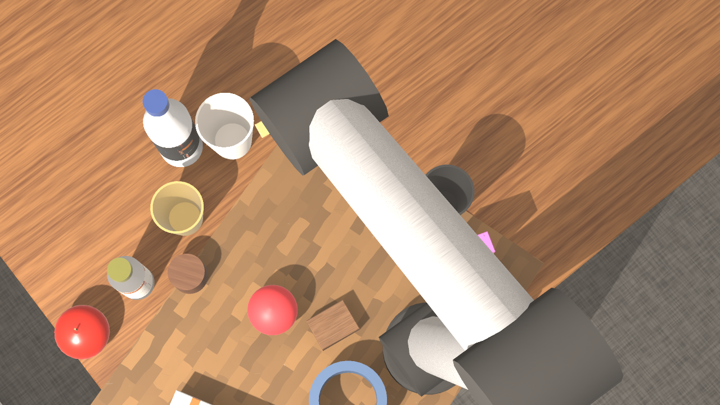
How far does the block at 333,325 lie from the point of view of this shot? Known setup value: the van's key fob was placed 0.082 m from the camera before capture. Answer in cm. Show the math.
Real span: about 5.6 cm
Edges: (314, 335), (351, 314)
Span in the image = sqrt((351 - 314)^2 + (335 - 314)^2) = 43 px
Focal length: about 1250 px
Depth = focal length * real span / span in the image = 1250 * 5.6 / 43 = 162.8 cm
